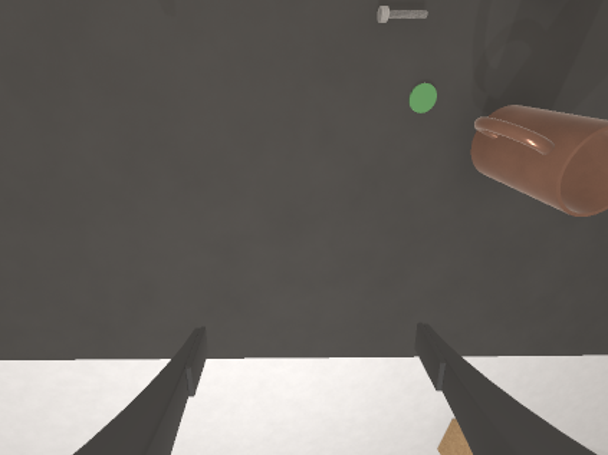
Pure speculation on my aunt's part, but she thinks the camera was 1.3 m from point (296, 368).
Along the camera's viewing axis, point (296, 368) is 1.515 m out.
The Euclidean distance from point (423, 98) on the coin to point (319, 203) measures 0.131 m.
